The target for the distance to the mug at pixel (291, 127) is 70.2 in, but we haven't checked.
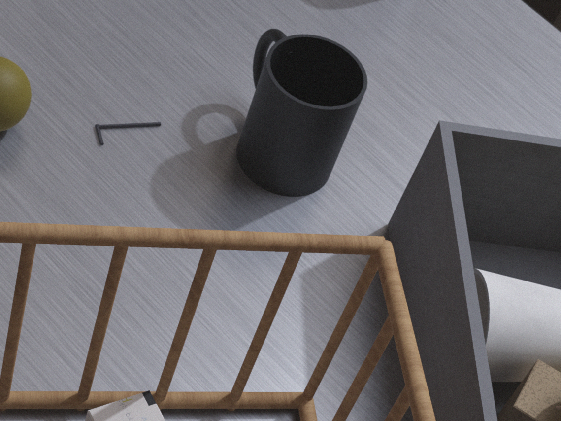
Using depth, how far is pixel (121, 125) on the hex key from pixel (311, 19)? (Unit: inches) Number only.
9
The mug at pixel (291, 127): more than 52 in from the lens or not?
no
